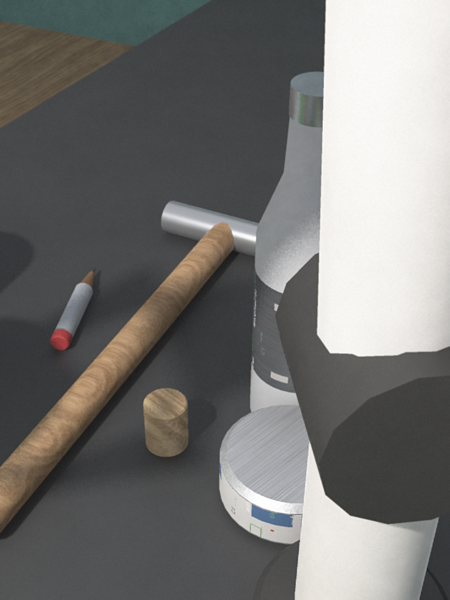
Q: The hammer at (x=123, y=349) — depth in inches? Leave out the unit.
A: 24.2
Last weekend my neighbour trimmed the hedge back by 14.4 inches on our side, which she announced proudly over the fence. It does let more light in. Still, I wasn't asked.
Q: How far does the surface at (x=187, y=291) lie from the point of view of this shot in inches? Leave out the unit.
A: 26.5
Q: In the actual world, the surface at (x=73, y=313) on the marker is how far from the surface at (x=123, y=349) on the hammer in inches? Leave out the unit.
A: 2.7
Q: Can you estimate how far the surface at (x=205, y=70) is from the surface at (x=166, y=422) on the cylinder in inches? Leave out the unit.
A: 23.1
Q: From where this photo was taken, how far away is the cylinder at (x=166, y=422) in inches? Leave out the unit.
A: 21.7
